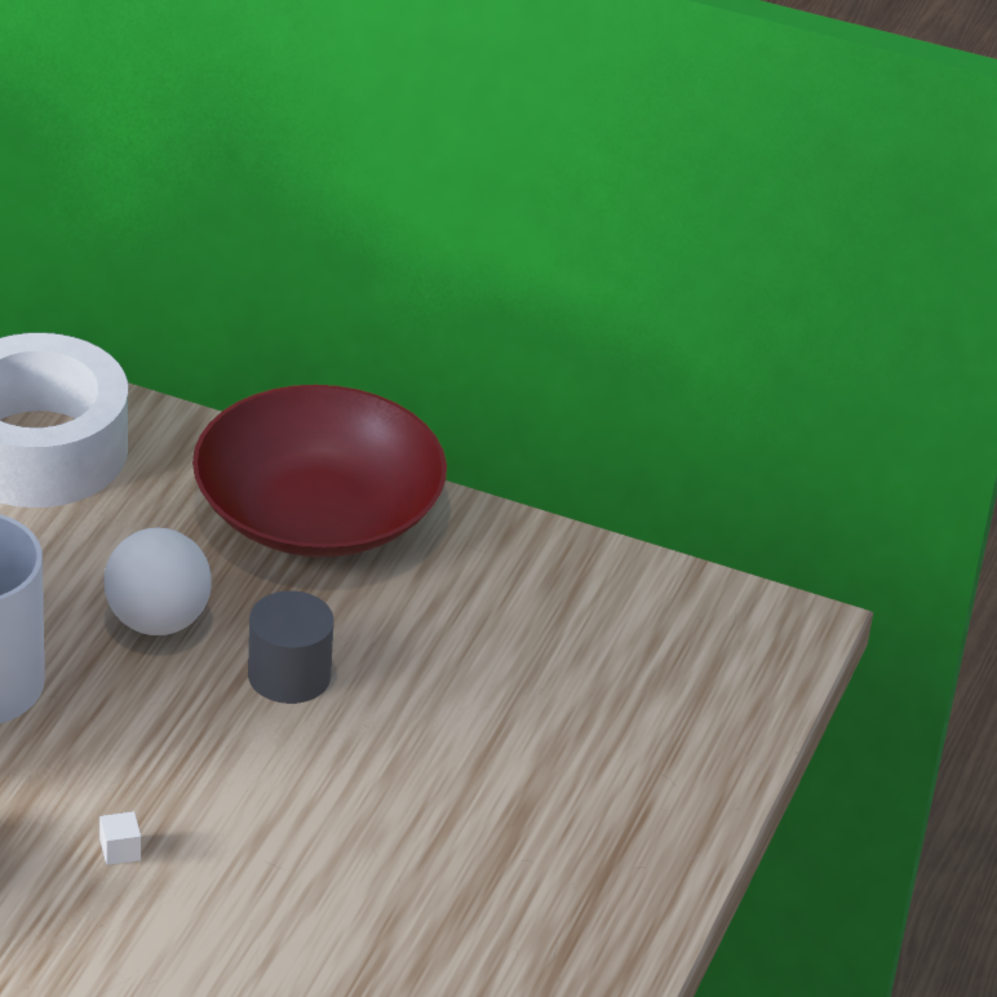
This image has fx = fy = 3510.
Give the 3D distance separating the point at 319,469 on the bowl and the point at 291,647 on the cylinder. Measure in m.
0.21
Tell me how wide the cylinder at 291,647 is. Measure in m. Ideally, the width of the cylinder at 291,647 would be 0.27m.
0.05
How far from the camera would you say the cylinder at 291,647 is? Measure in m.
1.98
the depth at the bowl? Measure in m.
2.16
